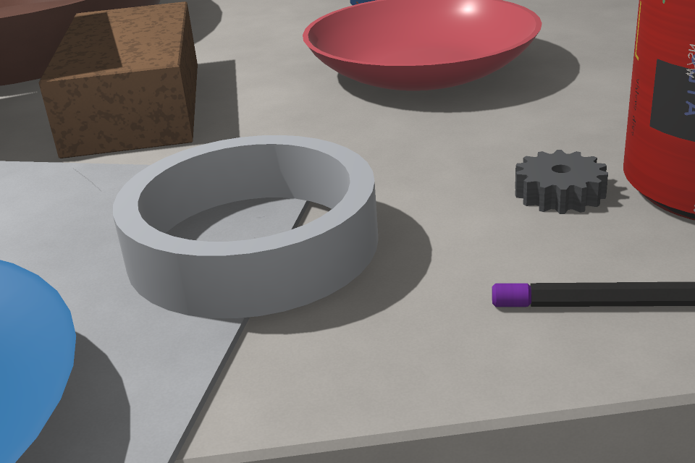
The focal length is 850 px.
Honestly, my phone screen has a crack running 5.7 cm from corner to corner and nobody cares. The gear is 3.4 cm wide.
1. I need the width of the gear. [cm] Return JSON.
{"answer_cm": 3.4}
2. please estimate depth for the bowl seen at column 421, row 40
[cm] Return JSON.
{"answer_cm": 49.7}
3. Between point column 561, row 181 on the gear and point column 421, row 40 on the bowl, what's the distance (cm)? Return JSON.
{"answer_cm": 20.4}
